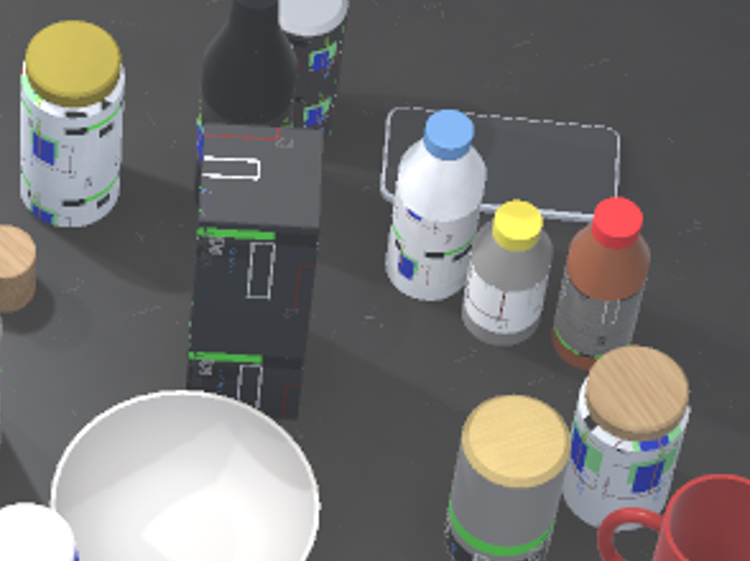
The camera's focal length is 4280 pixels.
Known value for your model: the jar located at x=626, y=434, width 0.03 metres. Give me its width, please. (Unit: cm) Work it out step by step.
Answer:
True span ~ 3.0 cm, as given
Answer: 3.0 cm
